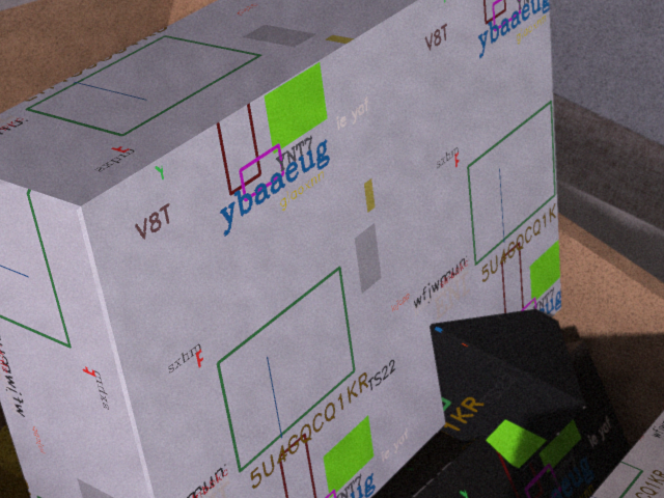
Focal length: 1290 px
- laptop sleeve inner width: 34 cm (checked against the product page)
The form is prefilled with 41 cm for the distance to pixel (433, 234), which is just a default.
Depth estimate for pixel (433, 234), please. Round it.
40 cm

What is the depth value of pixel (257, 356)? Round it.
34 cm

